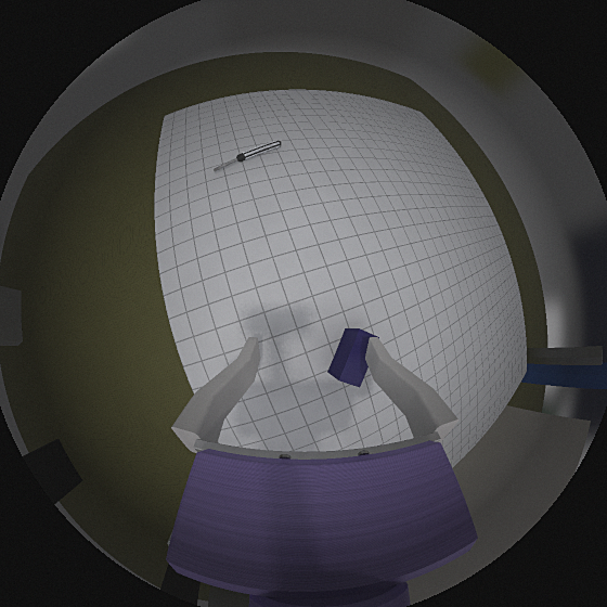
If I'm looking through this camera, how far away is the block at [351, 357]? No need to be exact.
17 cm
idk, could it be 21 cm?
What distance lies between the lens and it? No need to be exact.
17 cm
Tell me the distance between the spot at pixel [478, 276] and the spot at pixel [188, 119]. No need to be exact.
62 cm
